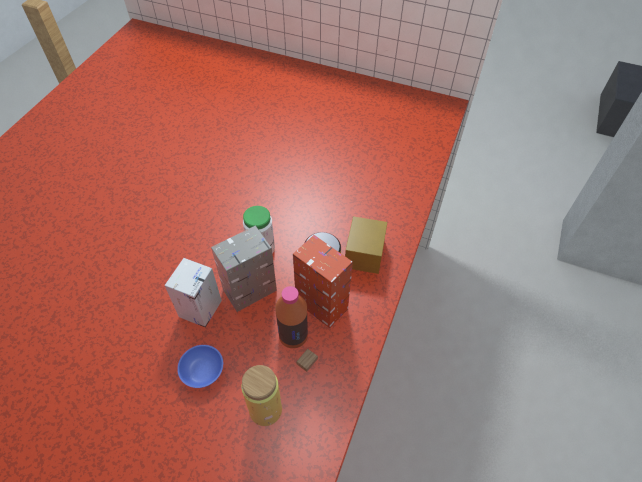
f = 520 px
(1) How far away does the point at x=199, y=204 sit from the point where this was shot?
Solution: 127.9 cm
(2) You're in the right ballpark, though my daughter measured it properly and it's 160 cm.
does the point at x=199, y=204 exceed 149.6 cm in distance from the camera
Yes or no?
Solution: Yes
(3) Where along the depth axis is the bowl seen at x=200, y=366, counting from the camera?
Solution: 128.2 cm
